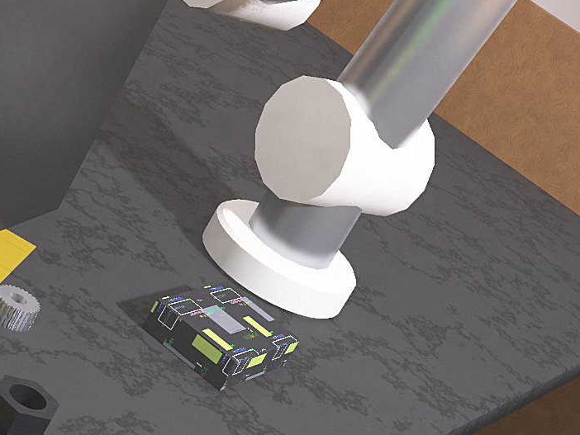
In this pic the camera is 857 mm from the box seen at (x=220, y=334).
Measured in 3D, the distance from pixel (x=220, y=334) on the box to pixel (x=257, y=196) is 303 mm.
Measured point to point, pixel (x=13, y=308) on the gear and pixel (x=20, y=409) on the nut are 97 mm apart.
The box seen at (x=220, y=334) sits 857 mm from the camera.
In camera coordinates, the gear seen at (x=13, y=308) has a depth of 781 mm.
